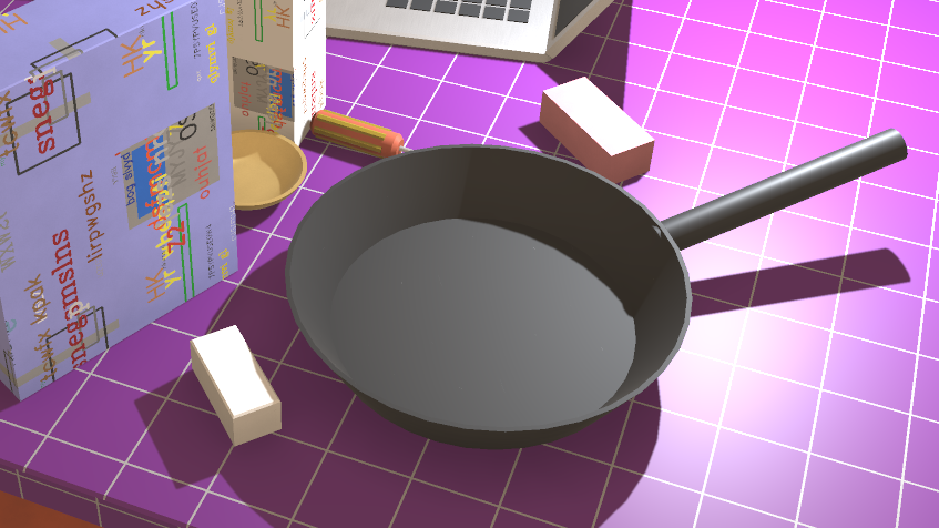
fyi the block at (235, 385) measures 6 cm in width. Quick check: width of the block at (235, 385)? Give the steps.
Actual span = 6.0 cm, as given
There's nothing to calculate: the width is 6.0 cm.
